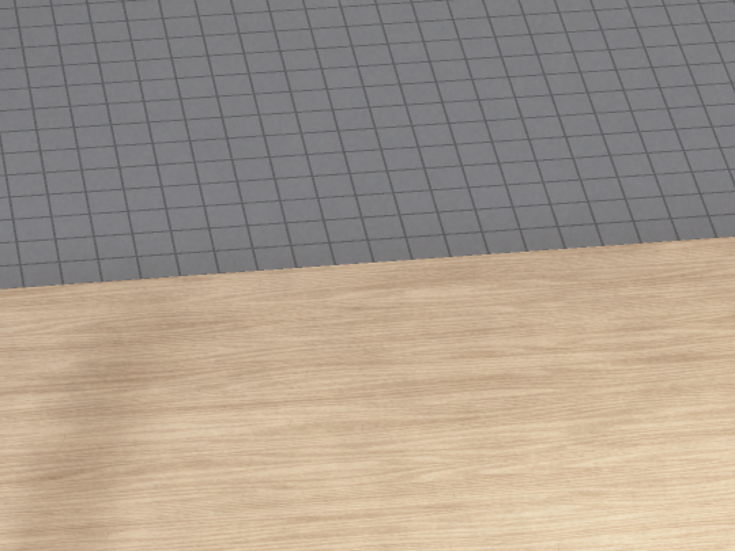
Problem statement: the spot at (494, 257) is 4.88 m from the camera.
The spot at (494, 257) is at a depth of 4.88 m.
